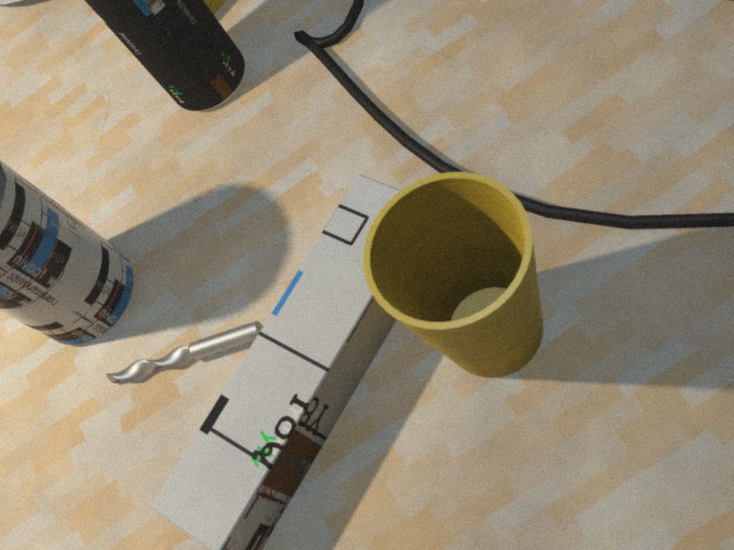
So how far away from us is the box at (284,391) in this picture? The camera is 42.8 centimetres from the box at (284,391).
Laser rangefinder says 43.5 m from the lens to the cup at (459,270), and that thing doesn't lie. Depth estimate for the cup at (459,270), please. Roughly 43.5 centimetres. The 43.5 m figure must have the wrong number or unit.
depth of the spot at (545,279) The camera is 44.8 centimetres from the spot at (545,279).
